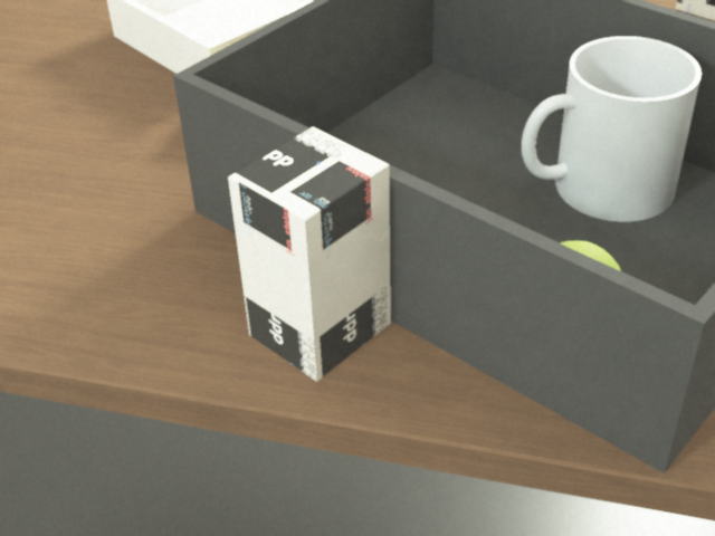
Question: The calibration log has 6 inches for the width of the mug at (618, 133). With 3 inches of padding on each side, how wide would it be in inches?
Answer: Going by the figure you gave, it's 12 inches.

